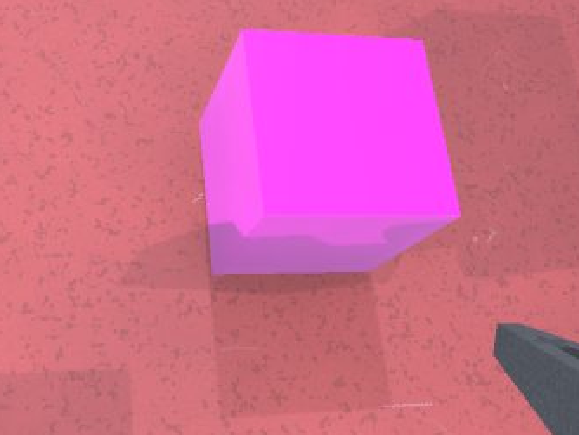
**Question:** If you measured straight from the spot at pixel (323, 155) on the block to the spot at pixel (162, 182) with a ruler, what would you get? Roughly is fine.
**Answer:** roughly 5 centimetres

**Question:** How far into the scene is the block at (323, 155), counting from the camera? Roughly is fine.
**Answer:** roughly 14 centimetres

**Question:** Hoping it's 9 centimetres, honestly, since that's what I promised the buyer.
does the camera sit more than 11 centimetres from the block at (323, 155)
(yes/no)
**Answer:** yes

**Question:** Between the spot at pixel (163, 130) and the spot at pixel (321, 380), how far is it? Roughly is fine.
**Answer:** roughly 7 centimetres

